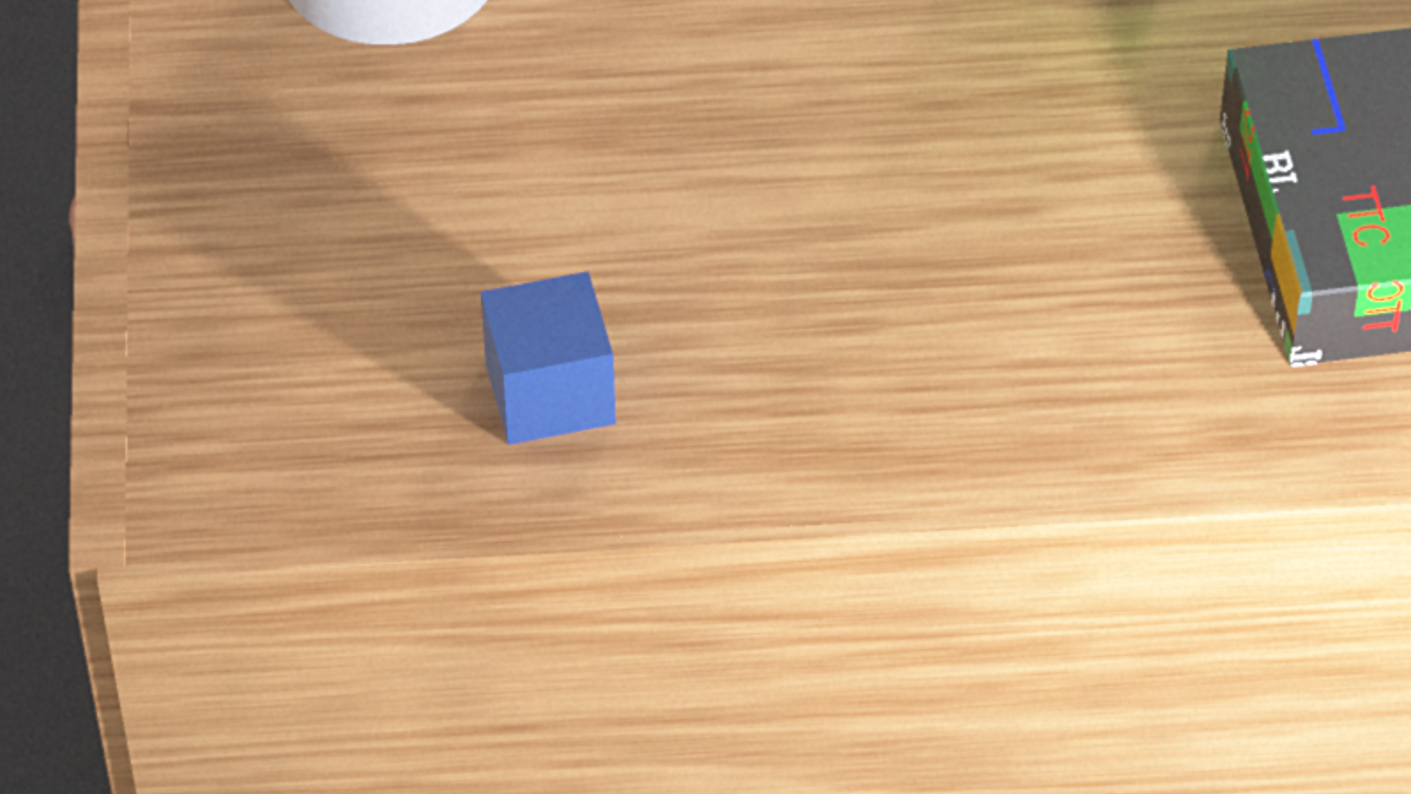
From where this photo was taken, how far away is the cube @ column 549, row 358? 117.1 cm
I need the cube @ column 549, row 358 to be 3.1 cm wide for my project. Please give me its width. 3 cm
